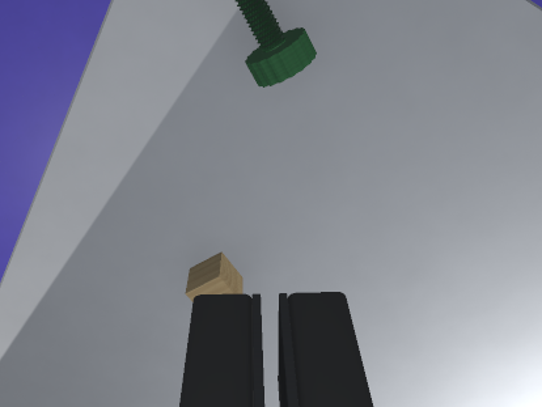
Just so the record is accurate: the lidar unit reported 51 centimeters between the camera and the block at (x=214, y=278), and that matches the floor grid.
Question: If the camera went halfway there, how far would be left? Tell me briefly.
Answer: That would be 25.5 centimeters.

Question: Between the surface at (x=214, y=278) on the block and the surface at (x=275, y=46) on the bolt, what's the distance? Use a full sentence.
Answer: The straight-line distance between the surface at (x=214, y=278) on the block and the surface at (x=275, y=46) on the bolt is 22.7 centimeters.

